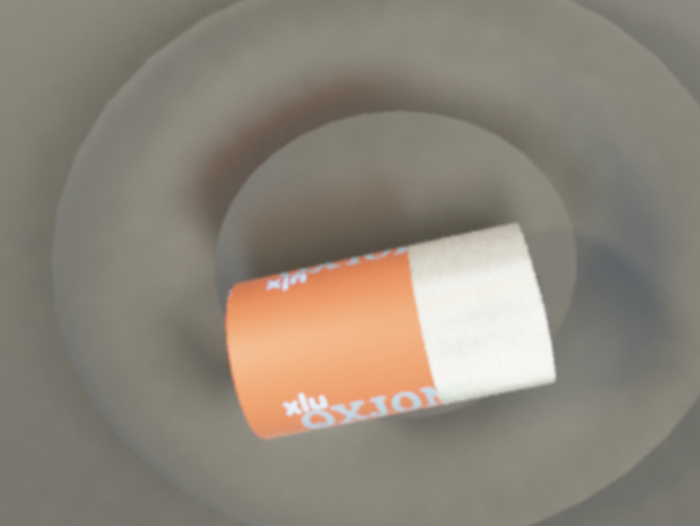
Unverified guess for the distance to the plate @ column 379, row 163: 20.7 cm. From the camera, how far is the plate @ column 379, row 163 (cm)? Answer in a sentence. Along the camera's viewing axis, the plate @ column 379, row 163 is 18.1 cm out.
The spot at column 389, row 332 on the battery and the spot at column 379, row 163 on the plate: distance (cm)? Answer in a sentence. Taking depth into account, the spot at column 389, row 332 on the battery and the spot at column 379, row 163 on the plate are 3.7 cm apart.
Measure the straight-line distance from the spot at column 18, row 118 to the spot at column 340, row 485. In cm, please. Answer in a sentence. A string stretched from the spot at column 18, row 118 to the spot at column 340, row 485 would measure 11.4 cm.
